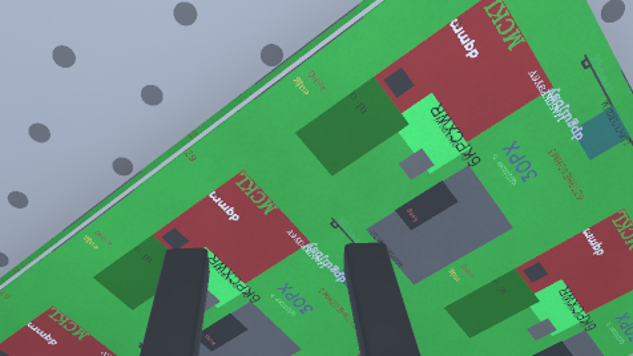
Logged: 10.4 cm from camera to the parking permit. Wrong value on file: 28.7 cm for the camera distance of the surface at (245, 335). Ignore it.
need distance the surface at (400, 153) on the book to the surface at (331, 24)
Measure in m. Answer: approx. 0.033 meters
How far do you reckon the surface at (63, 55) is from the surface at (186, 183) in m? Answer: approx. 0.04 meters
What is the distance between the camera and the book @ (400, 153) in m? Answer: approx. 0.141 meters
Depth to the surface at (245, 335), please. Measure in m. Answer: approx. 0.165 meters
